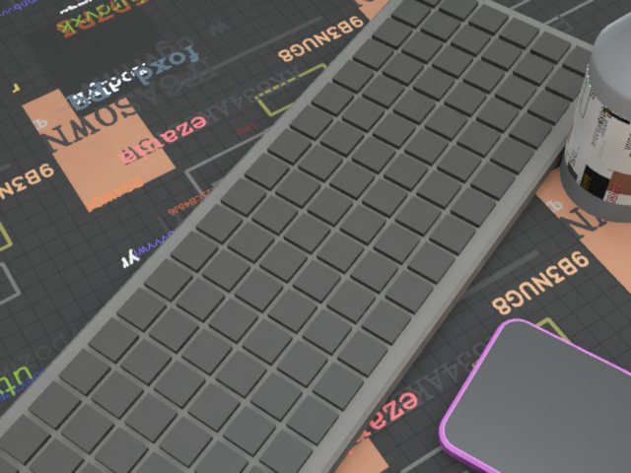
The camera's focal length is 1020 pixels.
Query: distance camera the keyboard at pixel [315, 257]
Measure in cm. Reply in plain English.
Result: 47.9 cm or so.
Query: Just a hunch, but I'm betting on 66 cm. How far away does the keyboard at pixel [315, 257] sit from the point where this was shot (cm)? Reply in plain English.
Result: Depth: 47.9 cm.
